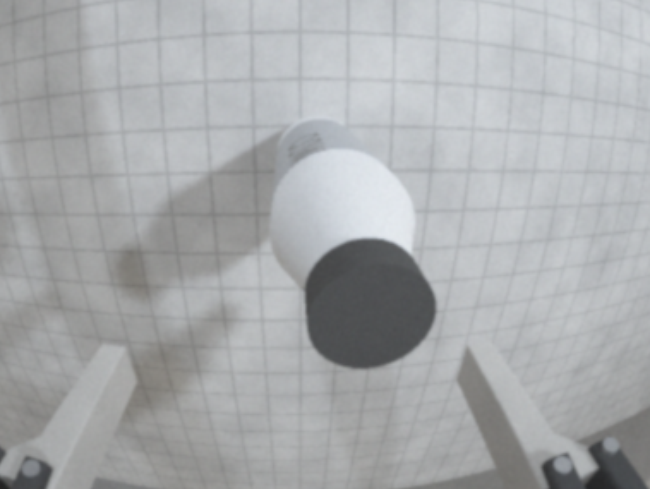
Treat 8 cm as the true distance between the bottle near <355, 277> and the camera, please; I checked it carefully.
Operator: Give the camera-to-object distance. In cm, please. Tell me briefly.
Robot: I'll go with the given 8 cm.
